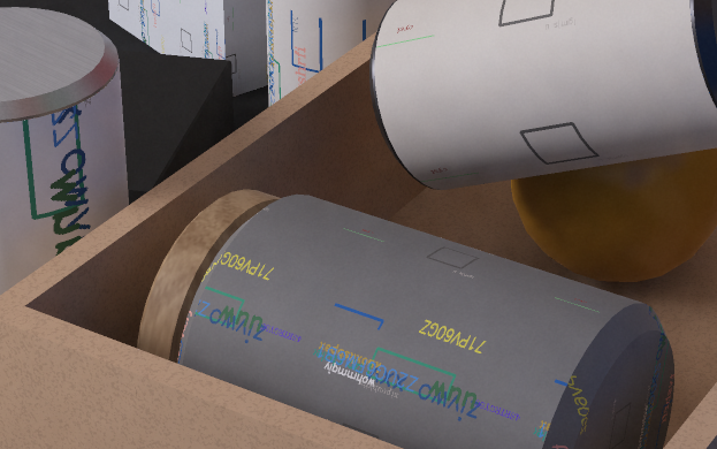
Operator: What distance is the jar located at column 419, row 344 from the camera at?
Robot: Around 55.4 centimetres
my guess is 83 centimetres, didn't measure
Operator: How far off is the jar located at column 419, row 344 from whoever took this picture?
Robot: Around 55.4 centimetres
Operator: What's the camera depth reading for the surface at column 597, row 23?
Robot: Around 60.3 centimetres
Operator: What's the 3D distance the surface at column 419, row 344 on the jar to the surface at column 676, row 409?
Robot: Around 13.7 centimetres
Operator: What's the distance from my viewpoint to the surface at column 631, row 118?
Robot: Around 60.7 centimetres
